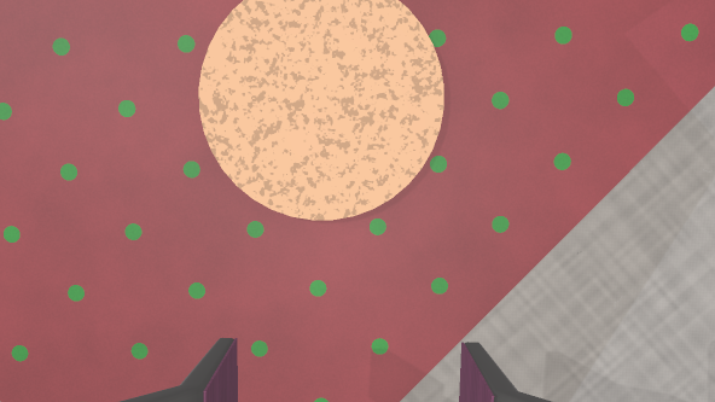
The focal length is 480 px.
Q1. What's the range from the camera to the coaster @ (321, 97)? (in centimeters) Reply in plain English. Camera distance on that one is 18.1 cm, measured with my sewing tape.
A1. It's 18.1 cm.

